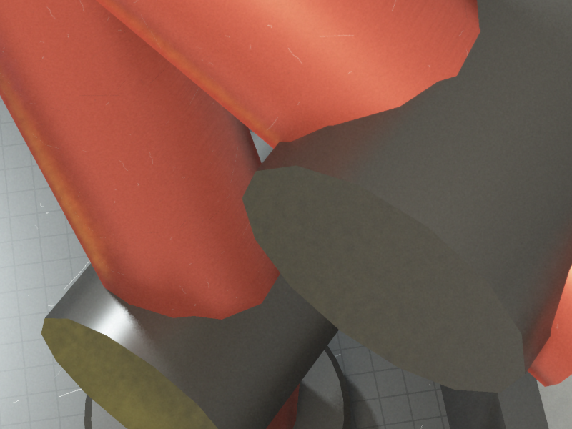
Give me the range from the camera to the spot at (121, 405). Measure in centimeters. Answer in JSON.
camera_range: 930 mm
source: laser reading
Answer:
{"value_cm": 93}
